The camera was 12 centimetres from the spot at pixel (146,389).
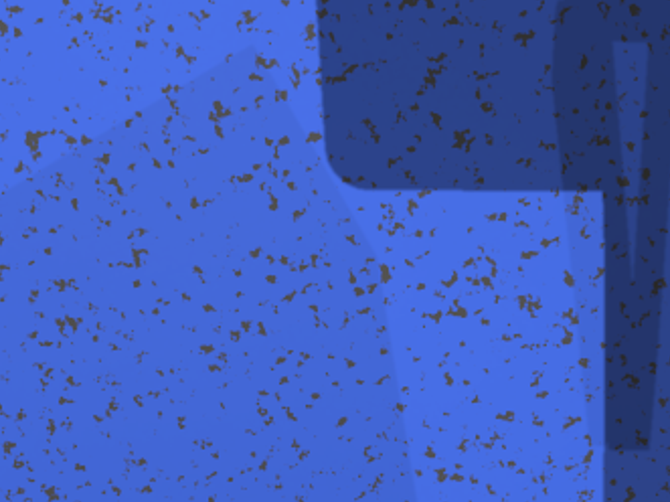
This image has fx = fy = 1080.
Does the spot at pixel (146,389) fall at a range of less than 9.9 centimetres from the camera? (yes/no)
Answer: no
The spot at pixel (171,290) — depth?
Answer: 11.7 centimetres
